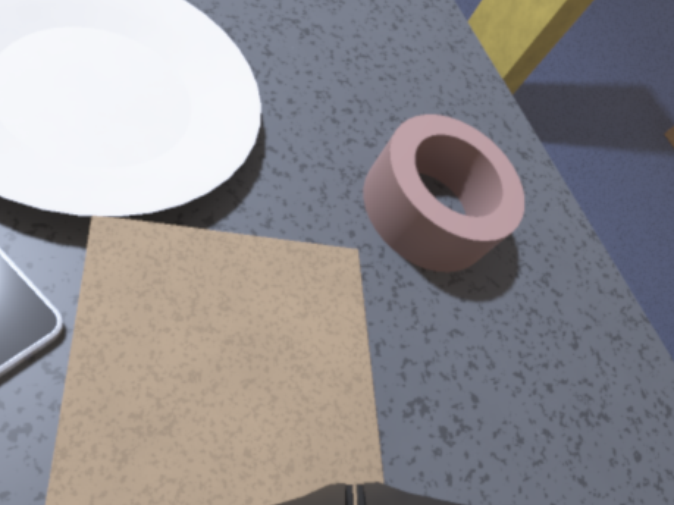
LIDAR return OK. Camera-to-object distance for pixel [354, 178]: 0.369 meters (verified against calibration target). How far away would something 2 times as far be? 0.738 meters
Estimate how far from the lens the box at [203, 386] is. about 0.223 meters
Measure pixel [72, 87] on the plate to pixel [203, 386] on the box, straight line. about 0.208 meters
